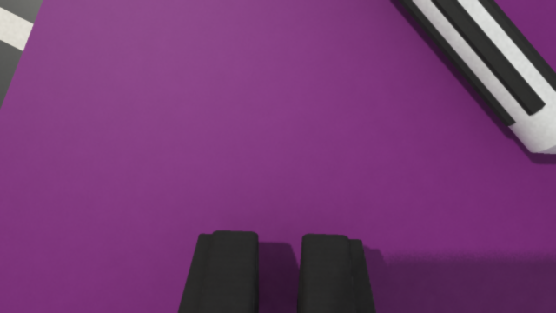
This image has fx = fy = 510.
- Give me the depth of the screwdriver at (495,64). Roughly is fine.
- 4 inches
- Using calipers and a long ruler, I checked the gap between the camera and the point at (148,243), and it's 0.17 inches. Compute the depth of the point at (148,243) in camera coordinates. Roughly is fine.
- I think there's been a mix-up: it looks like 4 inches, not 0.17 inches.
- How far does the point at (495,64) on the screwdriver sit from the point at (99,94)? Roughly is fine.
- 3 inches
